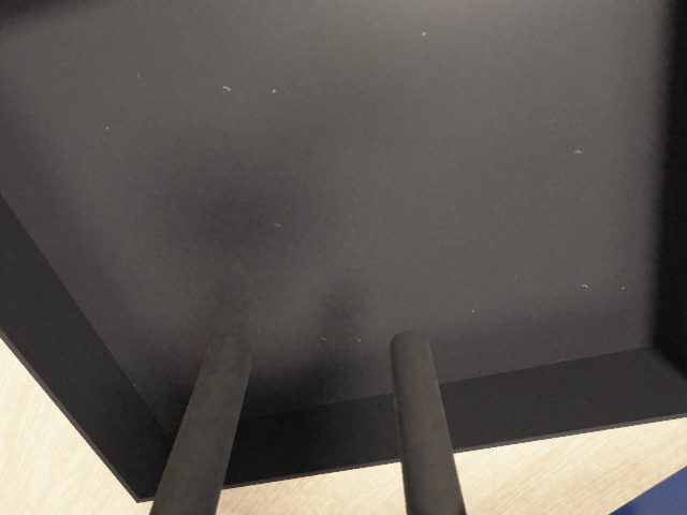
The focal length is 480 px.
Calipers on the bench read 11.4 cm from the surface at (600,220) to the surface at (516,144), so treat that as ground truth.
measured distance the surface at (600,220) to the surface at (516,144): 11.4 cm
